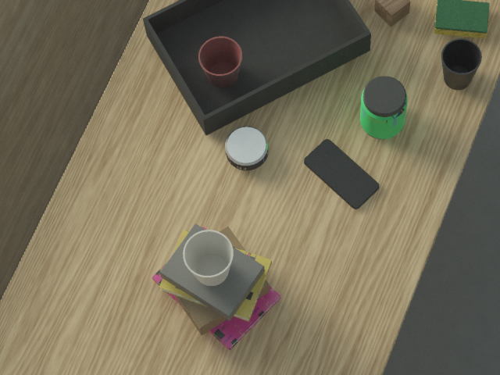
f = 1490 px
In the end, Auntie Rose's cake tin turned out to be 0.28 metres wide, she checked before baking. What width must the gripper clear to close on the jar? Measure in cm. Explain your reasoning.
Depth: about 286.8 cm
Endpoints: (361, 105), (405, 110)
Size in pixels = sqrt((405 - 361)^2 + (110 - 105)^2) = 44 px
True size = depth * size in pixels / focal length = 286.8 * 44 / 1490 = 8.5 cm
